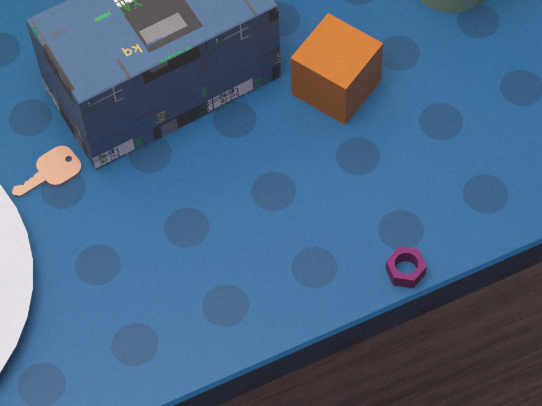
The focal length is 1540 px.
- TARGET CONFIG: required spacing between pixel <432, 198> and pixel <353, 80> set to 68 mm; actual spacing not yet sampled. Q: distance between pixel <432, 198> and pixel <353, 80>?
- 80 mm
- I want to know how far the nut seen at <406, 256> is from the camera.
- 841 mm
